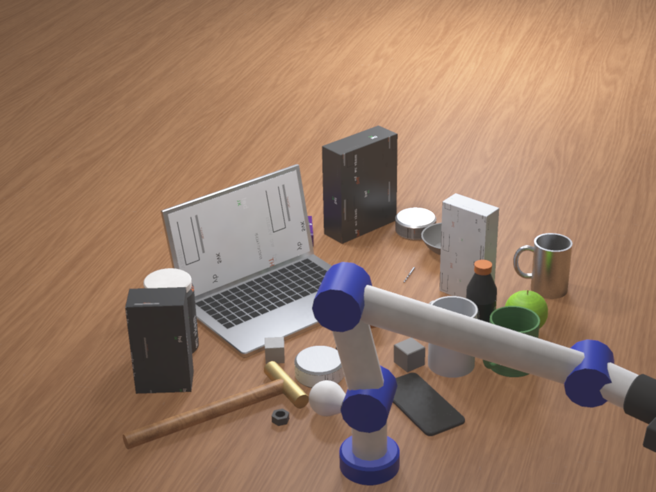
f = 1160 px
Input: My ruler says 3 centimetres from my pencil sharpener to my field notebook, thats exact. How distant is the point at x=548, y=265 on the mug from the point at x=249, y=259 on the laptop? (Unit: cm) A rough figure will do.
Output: 57 centimetres
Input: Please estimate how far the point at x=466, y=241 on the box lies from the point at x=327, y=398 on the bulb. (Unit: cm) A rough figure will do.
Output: 45 centimetres
